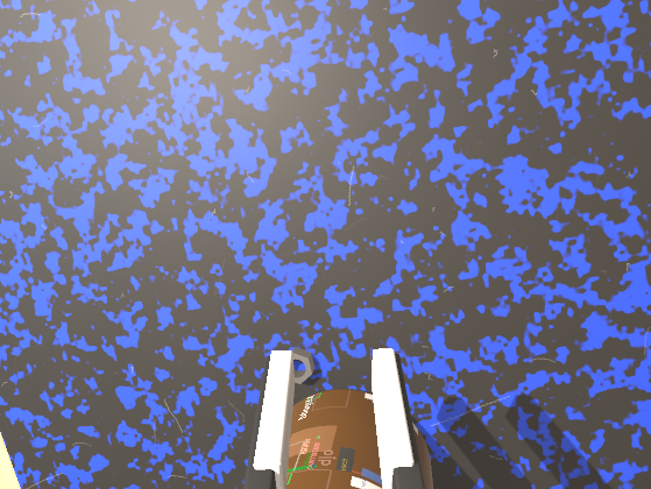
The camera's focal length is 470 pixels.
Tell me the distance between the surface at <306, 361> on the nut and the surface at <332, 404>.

~2.2 cm.

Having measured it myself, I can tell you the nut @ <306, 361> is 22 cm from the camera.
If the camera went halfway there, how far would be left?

11 cm.

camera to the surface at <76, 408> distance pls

~25.3 cm.

